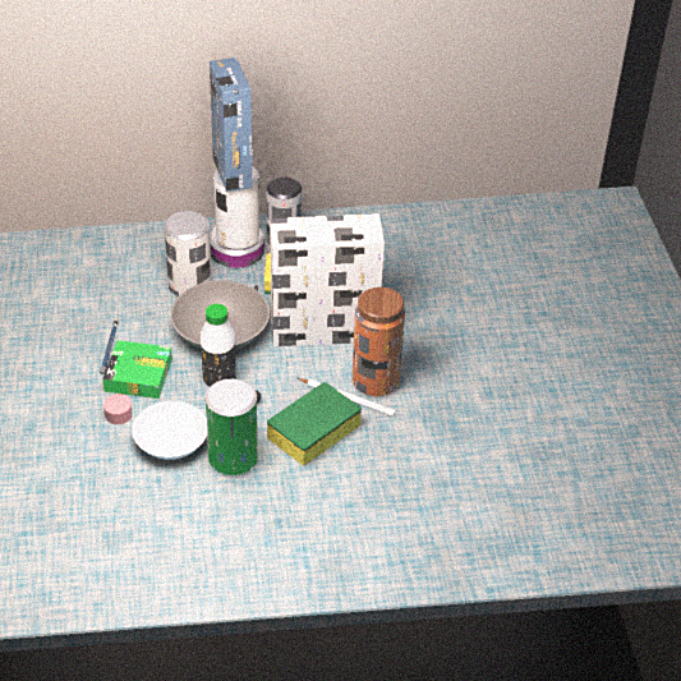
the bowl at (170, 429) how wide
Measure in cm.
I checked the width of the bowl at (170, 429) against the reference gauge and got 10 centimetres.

10 centimetres

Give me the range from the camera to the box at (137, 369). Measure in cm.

It's 202 centimetres away.

